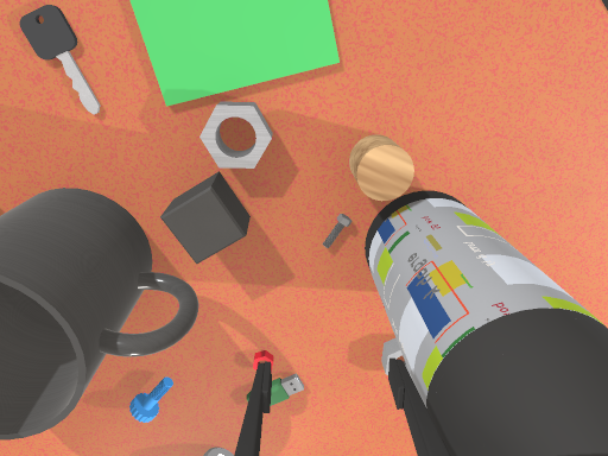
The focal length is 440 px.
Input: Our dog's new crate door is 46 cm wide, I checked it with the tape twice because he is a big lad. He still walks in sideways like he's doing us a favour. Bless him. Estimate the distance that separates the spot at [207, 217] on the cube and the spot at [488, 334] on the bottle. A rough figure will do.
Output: 14 cm.
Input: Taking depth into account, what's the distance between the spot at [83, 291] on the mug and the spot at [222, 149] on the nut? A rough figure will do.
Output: 10 cm.
